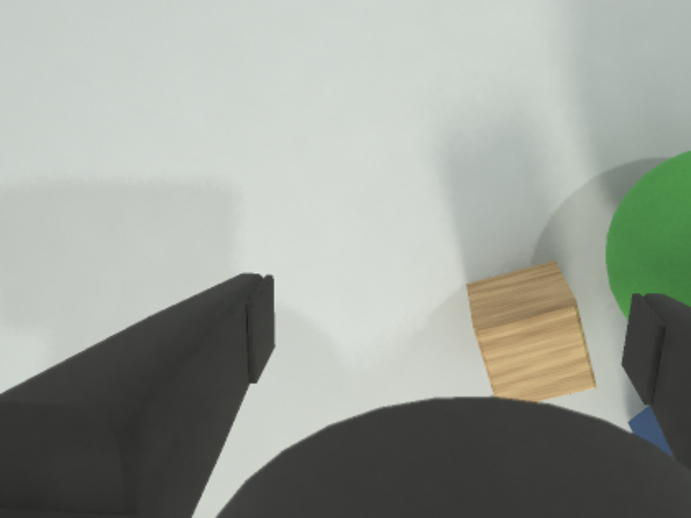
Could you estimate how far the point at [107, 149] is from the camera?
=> Approximately 182 millimeters.
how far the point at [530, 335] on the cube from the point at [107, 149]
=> Approximately 131 millimeters.
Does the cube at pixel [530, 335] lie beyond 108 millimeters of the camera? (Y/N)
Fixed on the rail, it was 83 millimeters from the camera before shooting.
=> N.
